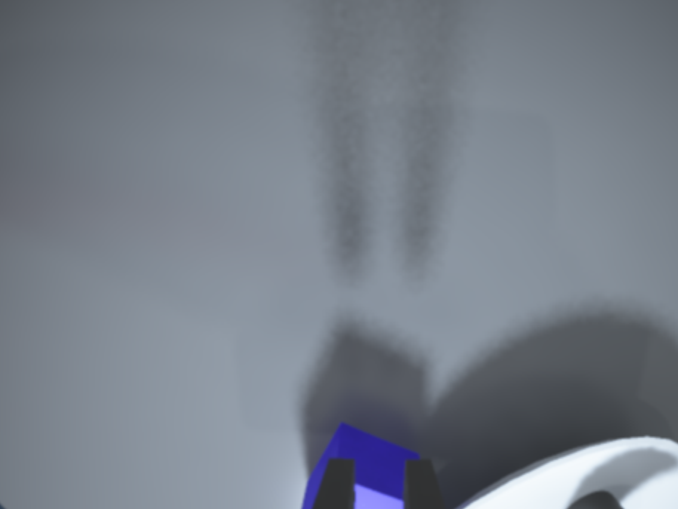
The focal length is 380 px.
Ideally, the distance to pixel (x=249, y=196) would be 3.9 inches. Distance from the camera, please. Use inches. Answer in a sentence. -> It's 5.1 inches away.
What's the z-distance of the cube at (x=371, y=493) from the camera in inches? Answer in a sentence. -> Its depth is about 3.9 inches.
